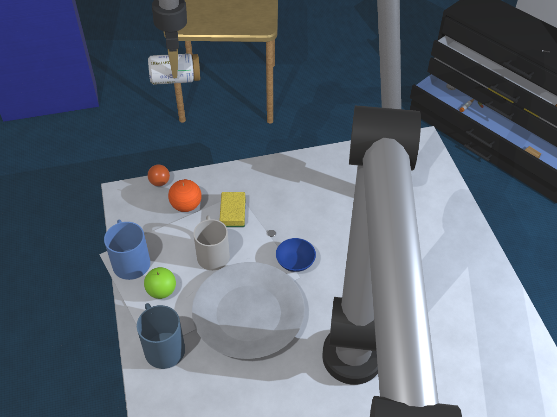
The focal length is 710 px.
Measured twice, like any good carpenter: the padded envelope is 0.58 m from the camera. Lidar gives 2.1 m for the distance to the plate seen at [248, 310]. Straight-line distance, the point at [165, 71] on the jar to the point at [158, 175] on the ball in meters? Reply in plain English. I get 0.4 m.
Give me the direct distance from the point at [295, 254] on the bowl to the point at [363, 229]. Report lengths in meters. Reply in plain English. Straight line: 0.6 m.
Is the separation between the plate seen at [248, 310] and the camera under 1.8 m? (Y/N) N.
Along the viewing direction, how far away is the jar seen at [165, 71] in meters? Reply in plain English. That's 2.1 m.
